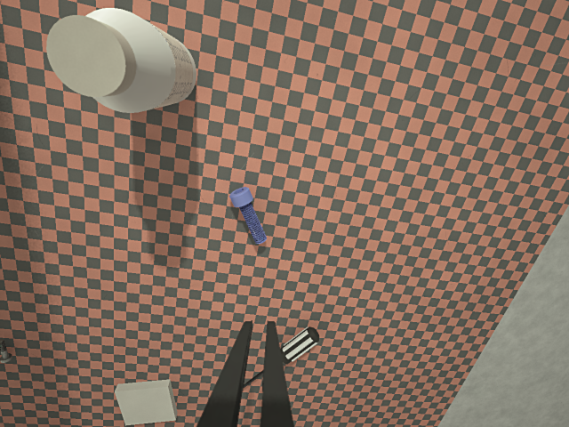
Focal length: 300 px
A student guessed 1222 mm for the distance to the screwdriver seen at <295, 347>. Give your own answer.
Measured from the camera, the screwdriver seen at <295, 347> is 336 mm away.
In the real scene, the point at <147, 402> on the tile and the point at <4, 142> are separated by 306 mm, point to point.
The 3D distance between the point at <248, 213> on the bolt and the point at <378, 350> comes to 247 mm.
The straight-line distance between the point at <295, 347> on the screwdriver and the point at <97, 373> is 226 mm.
